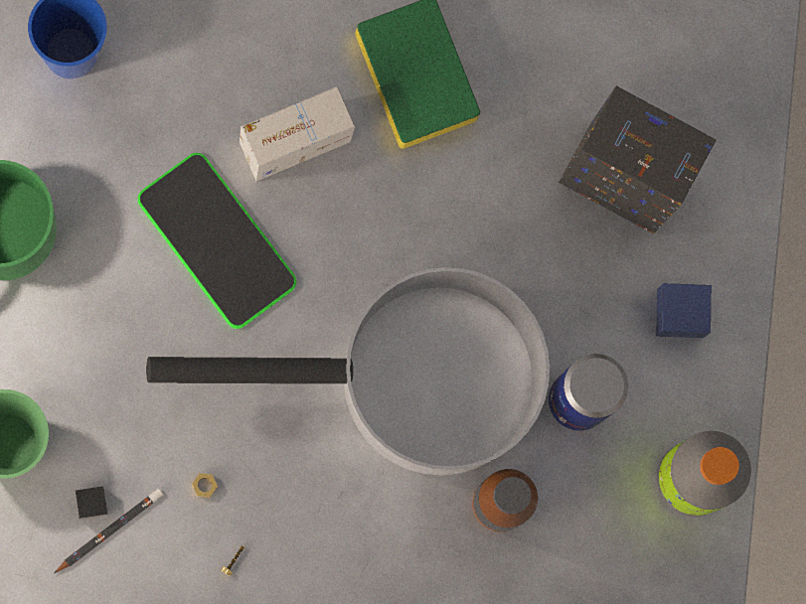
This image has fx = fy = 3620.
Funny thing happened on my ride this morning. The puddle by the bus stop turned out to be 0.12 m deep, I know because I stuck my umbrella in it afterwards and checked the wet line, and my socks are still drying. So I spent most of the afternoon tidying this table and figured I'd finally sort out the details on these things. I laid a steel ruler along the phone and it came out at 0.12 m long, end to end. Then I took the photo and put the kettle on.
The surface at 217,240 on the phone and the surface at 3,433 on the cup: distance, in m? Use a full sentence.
The 3D distance between the surface at 217,240 on the phone and the surface at 3,433 on the cup comes to 0.2 m.
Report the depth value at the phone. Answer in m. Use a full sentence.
The depth of the phone is 2.54 m.
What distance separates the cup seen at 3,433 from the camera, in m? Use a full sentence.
The camera is separated from the cup seen at 3,433 by 2.53 m.
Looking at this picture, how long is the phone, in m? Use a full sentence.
The overall length of the phone works out to 0.12 m.
